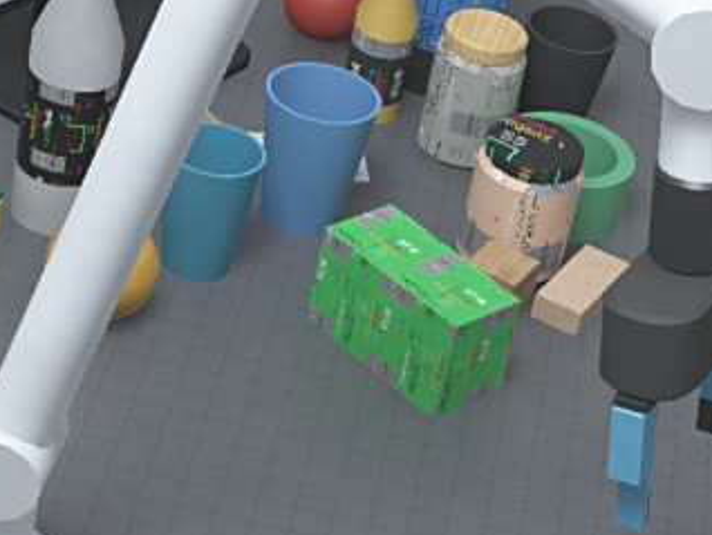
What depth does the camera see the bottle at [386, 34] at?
2 m.
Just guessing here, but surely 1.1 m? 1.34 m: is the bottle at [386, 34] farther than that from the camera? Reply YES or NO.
YES.
